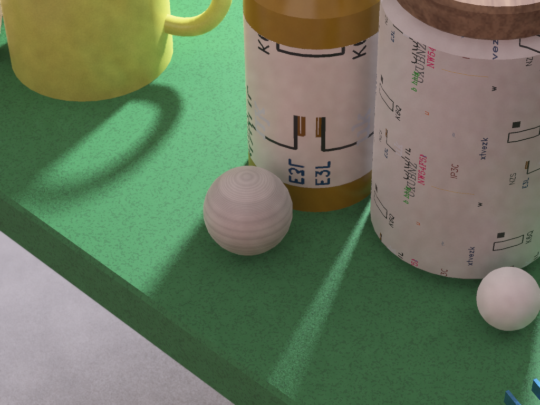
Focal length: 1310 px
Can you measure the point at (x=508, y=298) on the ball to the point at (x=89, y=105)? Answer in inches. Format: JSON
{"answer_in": 9.9}
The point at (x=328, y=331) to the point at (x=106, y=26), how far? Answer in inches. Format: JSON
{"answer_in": 7.9}
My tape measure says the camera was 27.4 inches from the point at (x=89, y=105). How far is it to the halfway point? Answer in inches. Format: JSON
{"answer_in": 13.7}
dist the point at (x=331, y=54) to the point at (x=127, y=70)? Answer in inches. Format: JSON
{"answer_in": 6.4}
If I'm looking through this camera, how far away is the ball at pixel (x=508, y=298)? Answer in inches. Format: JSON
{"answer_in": 21.7}
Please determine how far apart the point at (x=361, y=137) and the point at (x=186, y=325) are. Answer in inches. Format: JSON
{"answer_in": 4.7}
